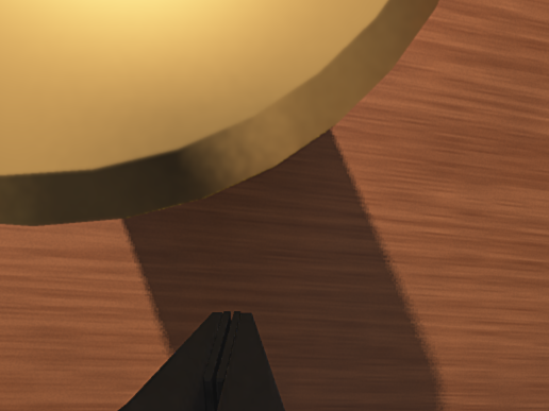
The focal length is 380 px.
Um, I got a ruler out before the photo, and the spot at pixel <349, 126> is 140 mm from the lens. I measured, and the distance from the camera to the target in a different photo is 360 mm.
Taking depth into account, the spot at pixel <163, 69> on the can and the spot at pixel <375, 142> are 125 mm apart.
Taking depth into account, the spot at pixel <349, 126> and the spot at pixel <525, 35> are 80 mm apart.
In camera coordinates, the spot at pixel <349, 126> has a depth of 140 mm.
